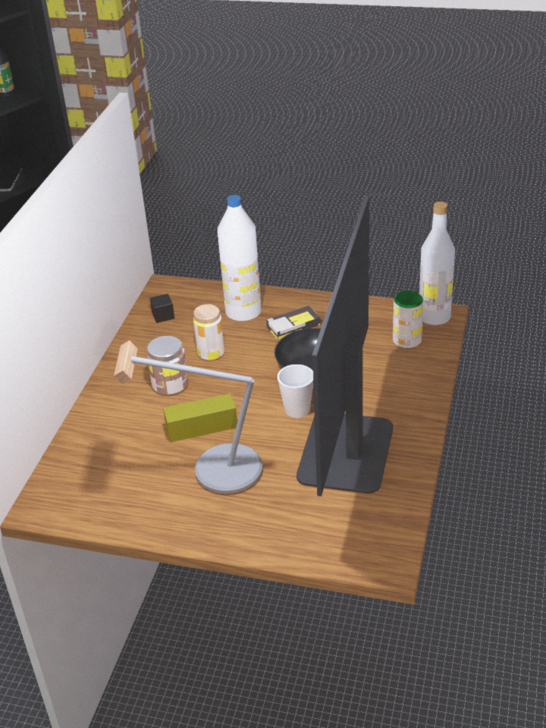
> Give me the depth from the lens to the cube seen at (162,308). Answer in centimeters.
252 centimetres
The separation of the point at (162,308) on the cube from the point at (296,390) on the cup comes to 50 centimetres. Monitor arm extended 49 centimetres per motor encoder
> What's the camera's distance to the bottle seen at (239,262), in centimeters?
243 centimetres
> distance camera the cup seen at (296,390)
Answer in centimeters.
219 centimetres
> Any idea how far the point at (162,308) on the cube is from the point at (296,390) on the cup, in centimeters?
50 centimetres
